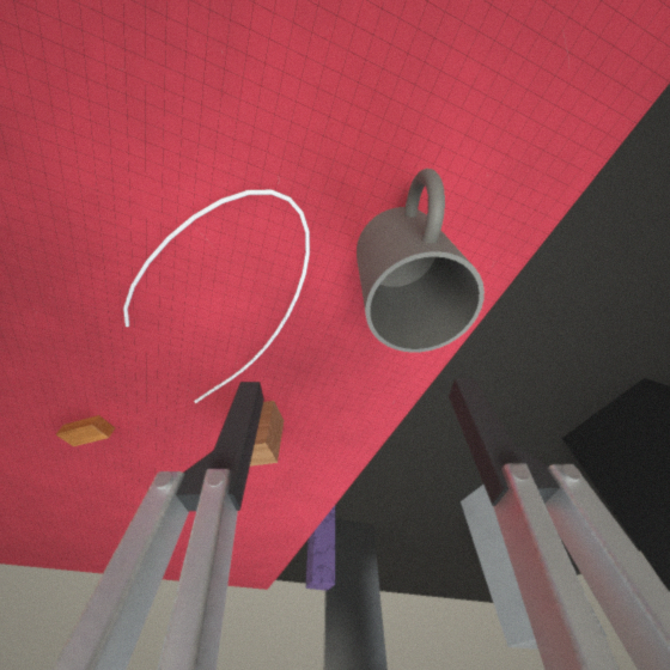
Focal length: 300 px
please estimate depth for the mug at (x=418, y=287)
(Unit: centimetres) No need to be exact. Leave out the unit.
29

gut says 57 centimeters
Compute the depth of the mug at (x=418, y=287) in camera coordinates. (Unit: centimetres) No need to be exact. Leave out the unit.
29

